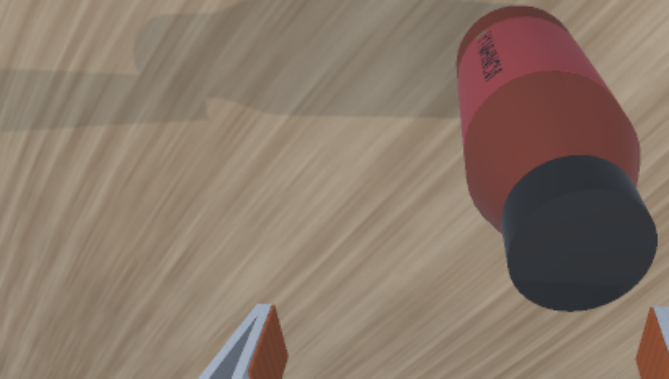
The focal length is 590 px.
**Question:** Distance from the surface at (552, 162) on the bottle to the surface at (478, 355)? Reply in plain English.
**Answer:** roughly 7 in

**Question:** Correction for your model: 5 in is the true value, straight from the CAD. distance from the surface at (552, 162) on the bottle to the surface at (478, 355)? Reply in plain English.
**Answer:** I get 5 in.

